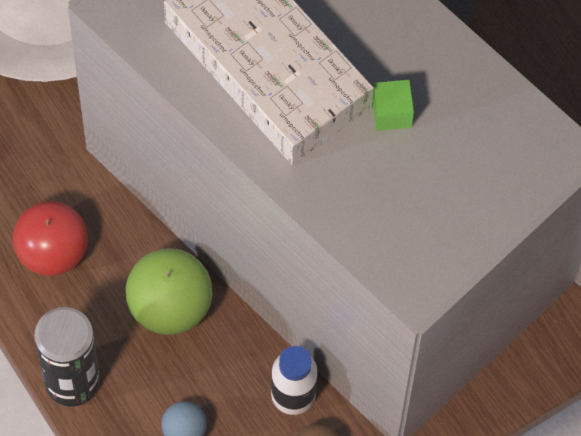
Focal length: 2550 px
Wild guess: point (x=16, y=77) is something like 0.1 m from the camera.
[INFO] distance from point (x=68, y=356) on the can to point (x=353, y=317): 0.27 m
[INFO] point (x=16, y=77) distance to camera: 2.55 m
